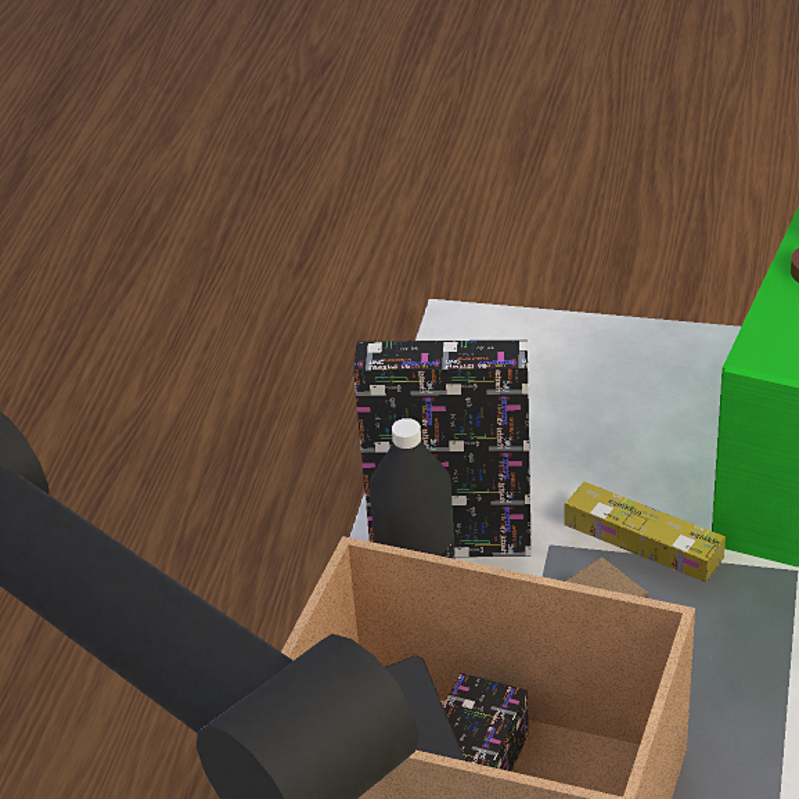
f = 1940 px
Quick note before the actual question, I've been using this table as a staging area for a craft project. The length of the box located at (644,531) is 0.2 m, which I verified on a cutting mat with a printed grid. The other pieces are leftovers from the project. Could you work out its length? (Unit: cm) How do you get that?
True size = 20.0 cm (from the question)
So the length is 20.0 cm.
